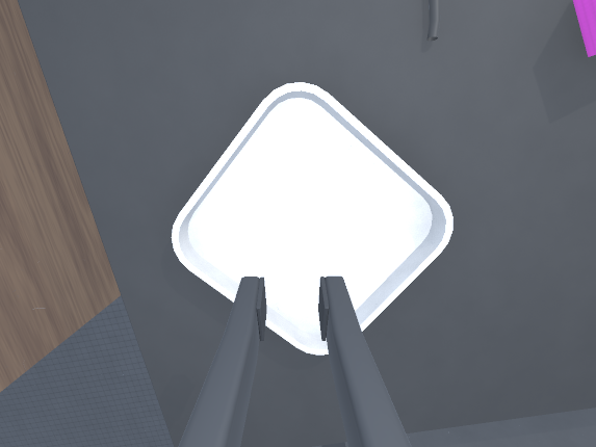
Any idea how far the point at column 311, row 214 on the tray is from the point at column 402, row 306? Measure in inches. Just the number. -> 4.1
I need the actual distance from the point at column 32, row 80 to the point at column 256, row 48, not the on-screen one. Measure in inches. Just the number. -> 26.8
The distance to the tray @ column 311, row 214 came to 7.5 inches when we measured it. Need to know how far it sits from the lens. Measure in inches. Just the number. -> 7.5
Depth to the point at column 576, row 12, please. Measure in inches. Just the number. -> 6.7
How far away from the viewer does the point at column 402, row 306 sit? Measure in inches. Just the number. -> 8.4
